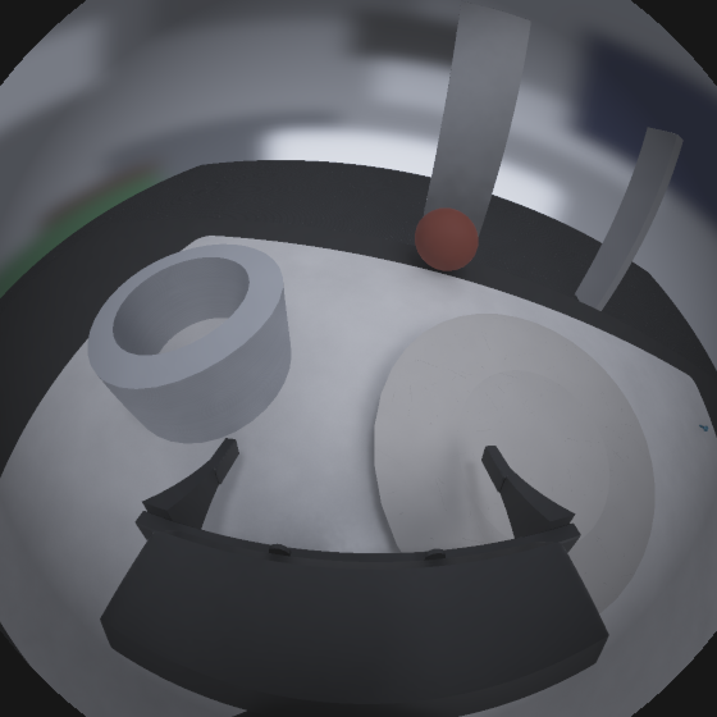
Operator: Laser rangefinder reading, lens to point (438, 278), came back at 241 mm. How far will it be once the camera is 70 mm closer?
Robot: It works out to 171 mm.
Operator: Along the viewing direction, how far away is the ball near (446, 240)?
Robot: 208 mm from the camera.
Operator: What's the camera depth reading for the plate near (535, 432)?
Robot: The camera is 139 mm from the plate near (535, 432).
